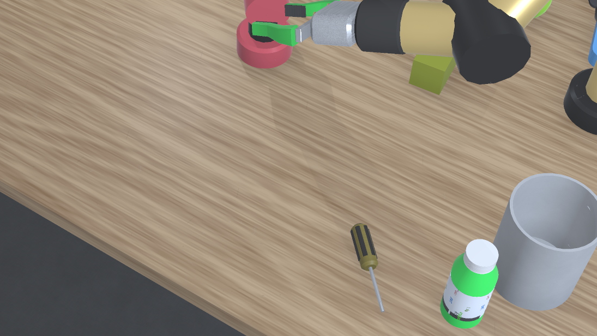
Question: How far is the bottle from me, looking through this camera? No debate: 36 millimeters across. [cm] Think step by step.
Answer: True size ≈ 3.6 cm (from the question)
Edge pixels: (449, 276), (493, 290)
Size in the image = √((493 - 449)² + (290 - 276)²) = 46 px
Focal length ≈ 940 px
Depth = focal length × true size / size in the image = 940 × 3.6 / 46 = 73.6 cm
